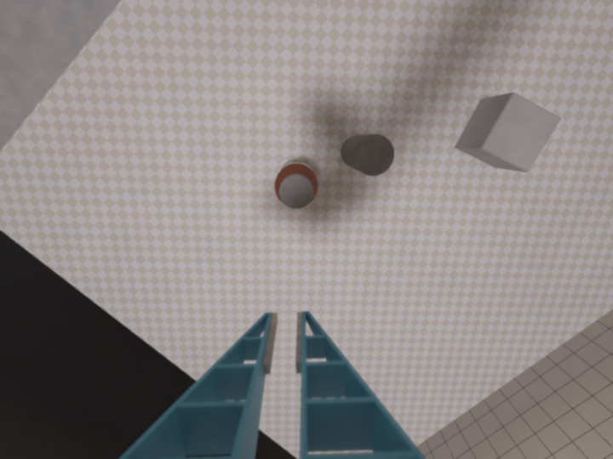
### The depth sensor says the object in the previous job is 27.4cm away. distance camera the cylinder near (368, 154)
29.3cm

